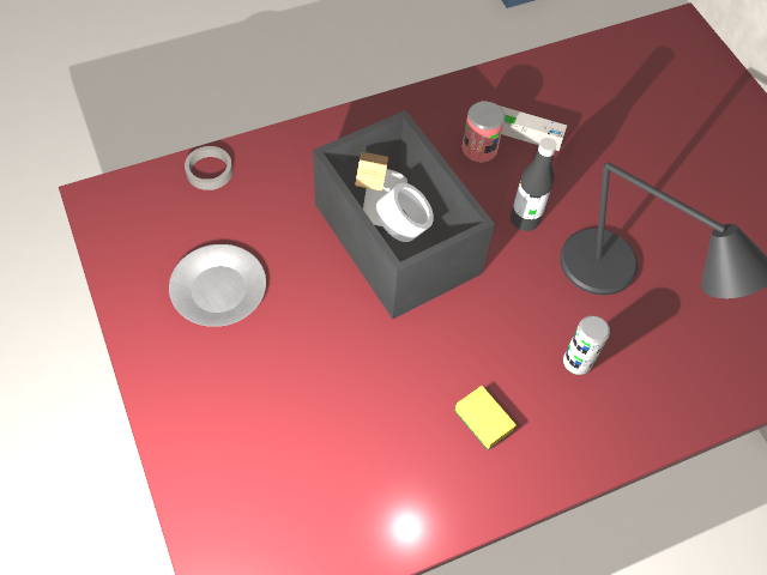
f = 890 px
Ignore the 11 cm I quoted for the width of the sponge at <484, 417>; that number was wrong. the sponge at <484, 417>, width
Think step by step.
Distance ≈ 153.0 cm
Endpoints: (468, 397), (502, 438)
Apparent span = sqrt((502 - 468)^2 + (438 - 397)^2) = 53 px
Real span = distance * apparent span / focal length = 153.0 * 53 / 890 = 9.1 cm
